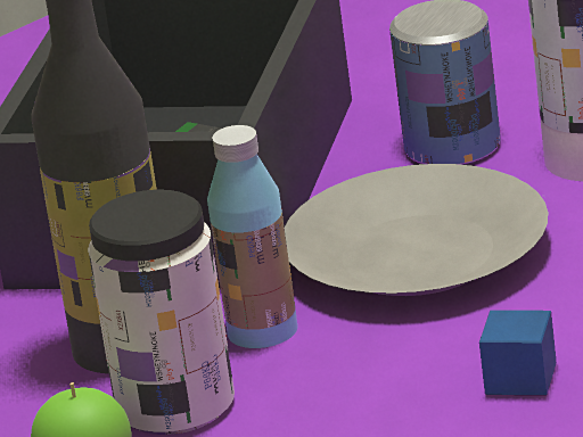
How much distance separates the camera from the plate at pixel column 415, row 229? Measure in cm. 249 centimetres.
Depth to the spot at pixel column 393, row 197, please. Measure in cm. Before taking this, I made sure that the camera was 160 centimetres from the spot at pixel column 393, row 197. 160 centimetres.
